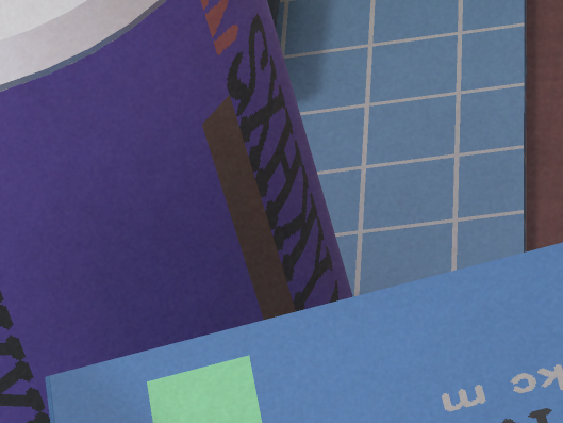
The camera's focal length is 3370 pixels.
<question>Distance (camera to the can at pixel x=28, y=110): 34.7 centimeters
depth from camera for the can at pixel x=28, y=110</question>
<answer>34.7 centimeters</answer>
